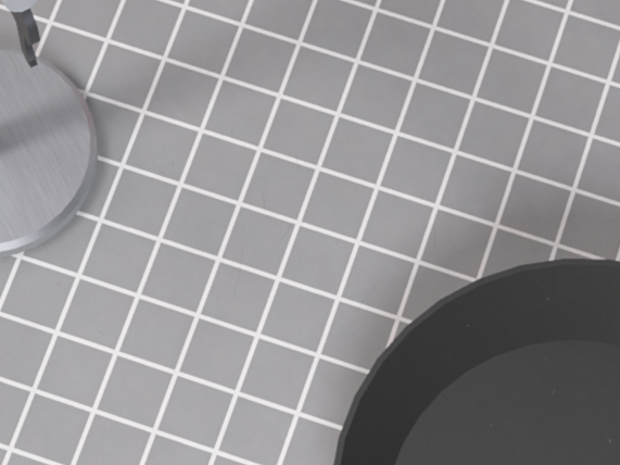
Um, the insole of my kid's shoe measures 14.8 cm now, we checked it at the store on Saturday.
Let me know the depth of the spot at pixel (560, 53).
124.5 cm
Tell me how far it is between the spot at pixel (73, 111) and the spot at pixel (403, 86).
16.6 cm
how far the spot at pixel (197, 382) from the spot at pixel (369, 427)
9.2 cm
